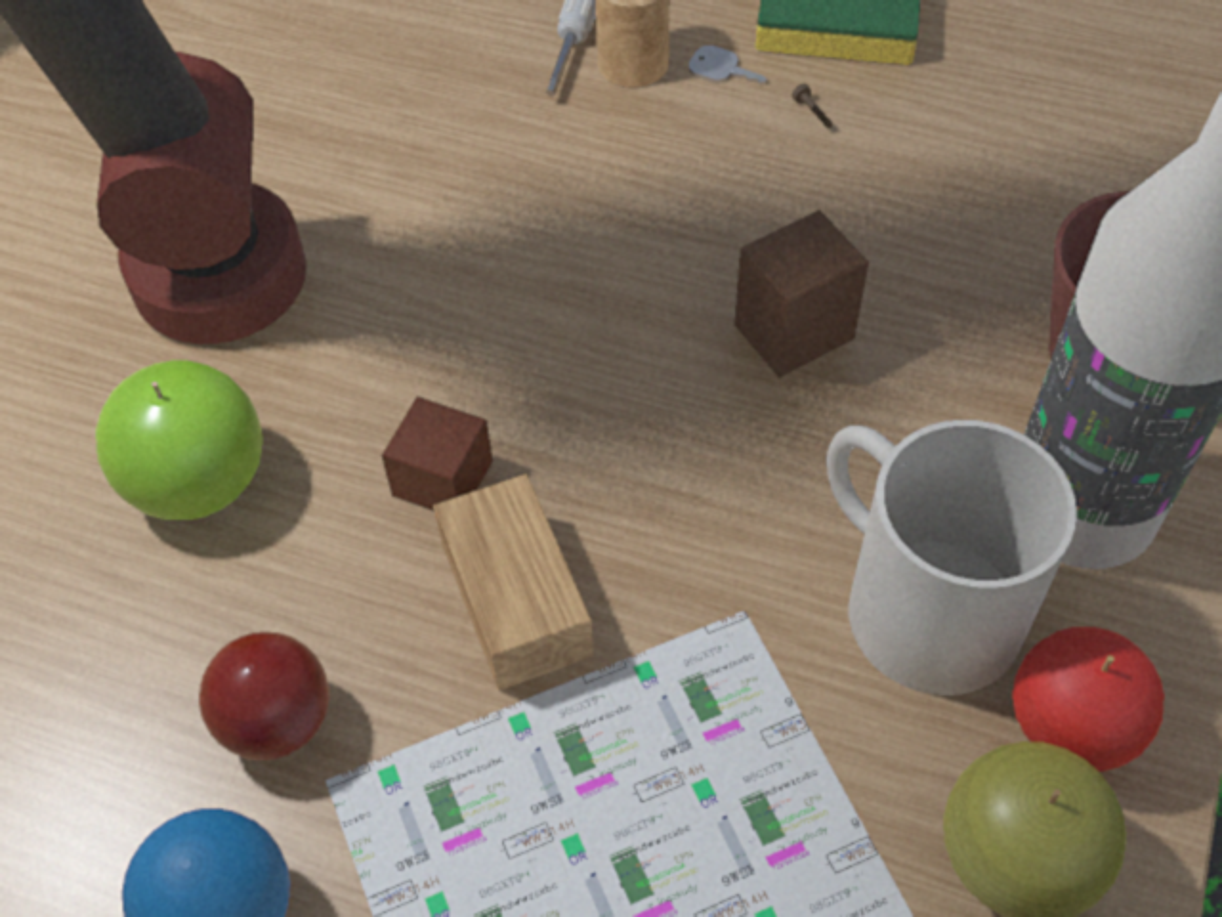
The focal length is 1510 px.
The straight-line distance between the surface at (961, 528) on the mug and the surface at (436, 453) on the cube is 255 millimetres.
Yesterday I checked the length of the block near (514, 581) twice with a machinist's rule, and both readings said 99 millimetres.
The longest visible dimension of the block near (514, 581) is 99 millimetres.
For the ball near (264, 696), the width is 58 millimetres.
